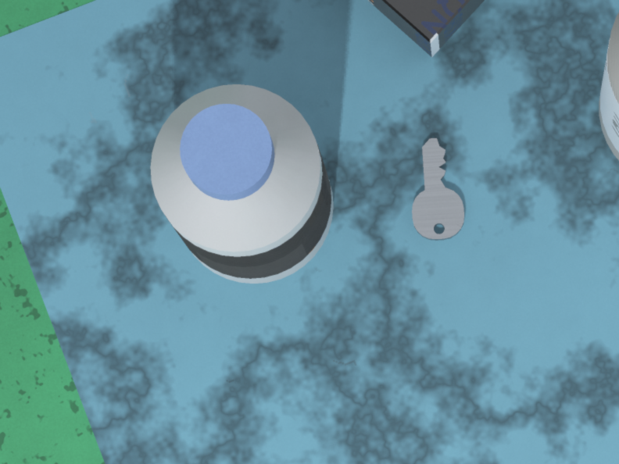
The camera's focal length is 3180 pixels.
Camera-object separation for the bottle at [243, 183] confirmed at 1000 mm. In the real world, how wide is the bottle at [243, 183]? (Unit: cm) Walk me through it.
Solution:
Depth = 100.0 cm, as given
Opposite edges: (175, 229), (314, 137)
Size in the image = sqrt((314 - 175)**2 + (229 - 137)**2) = 167 px
Actual size = depth * size in the image / focal length = 100.0 * 167 / 3180 = 5.3 cm
